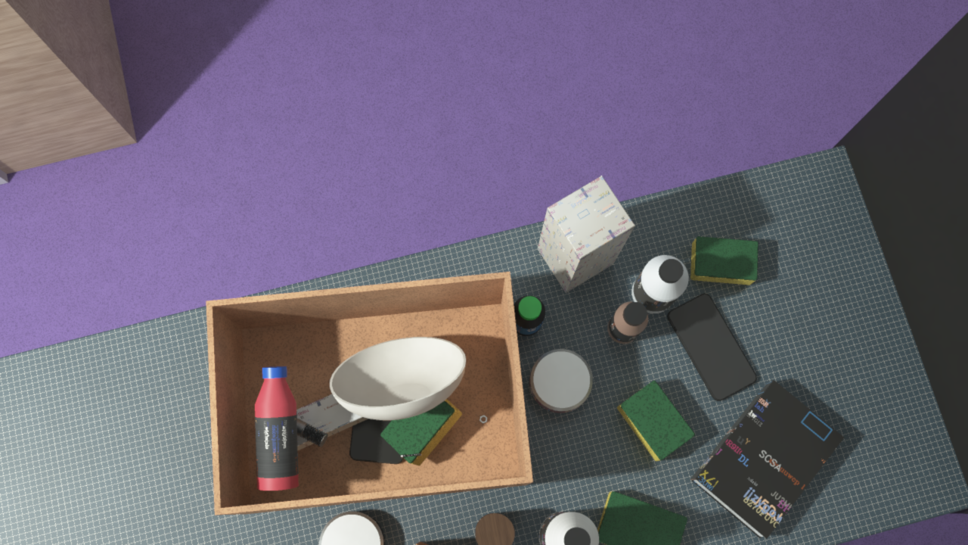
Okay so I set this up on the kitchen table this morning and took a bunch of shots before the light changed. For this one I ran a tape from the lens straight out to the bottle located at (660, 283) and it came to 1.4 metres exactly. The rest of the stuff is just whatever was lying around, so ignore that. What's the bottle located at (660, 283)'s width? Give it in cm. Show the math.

Distance = 140.0 cm (given)
Edges: (643, 269), (677, 298)
Apparent span = √((677 − 643)² + (298 − 269)²) = 45 px
Focal length ≈ 1020 px
Real span = distance × apparent span ÷ focal length = 140.0 × 45 ÷ 1020 = 6.2 cm
